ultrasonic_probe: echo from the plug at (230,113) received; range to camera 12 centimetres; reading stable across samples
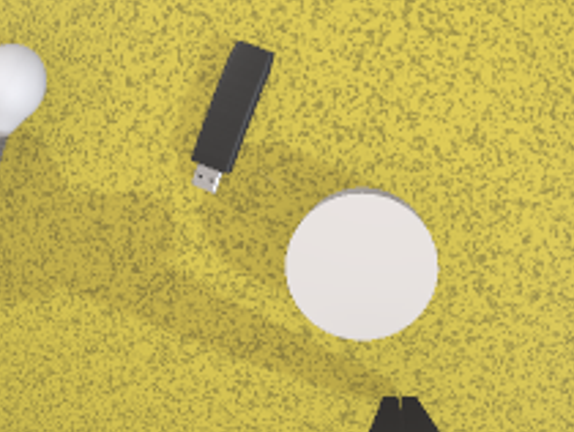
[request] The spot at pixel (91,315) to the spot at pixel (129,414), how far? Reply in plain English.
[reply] 3.8 centimetres
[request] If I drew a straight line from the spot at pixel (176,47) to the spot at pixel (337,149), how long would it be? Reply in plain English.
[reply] Straight line: 5.5 centimetres.
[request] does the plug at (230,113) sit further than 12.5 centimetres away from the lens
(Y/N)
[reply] N
